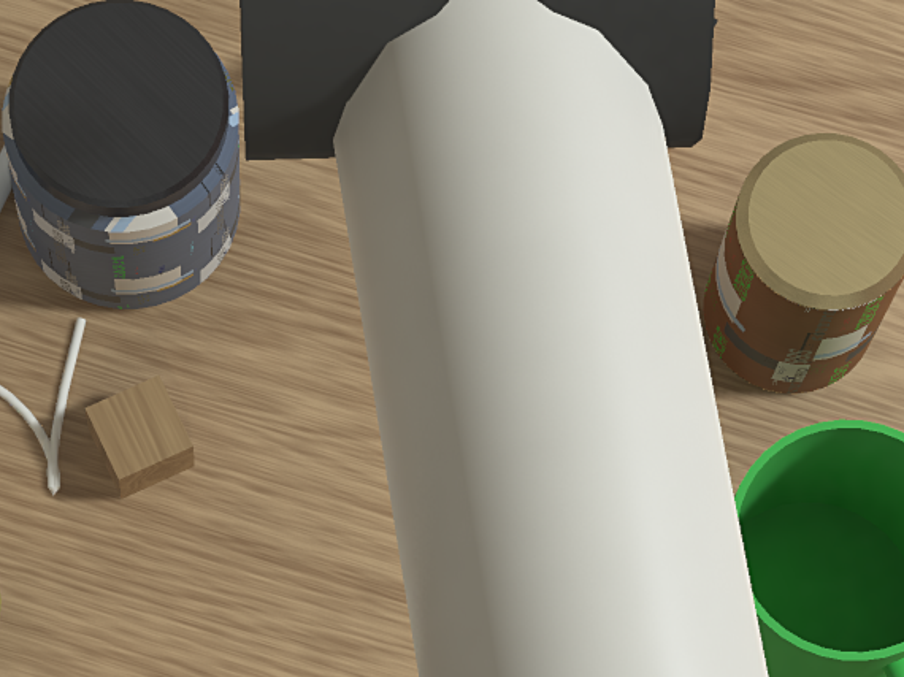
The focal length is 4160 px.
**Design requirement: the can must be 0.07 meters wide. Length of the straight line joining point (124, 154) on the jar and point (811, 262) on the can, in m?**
It's about 0.25 meters.

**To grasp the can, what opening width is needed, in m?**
The can: about 0.06 meters.

